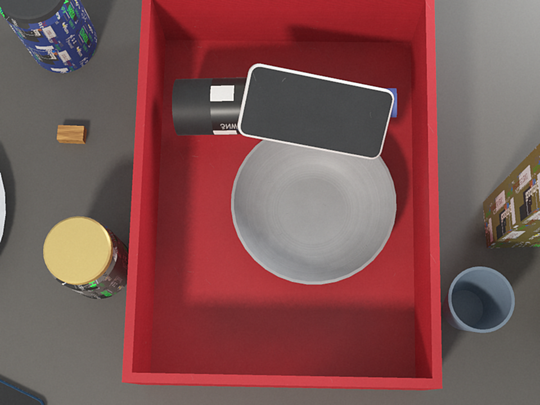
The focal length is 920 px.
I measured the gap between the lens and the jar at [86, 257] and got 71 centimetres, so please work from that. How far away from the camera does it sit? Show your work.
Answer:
Depth = 71.0 cm (your figure)
Answer: 71.0 cm
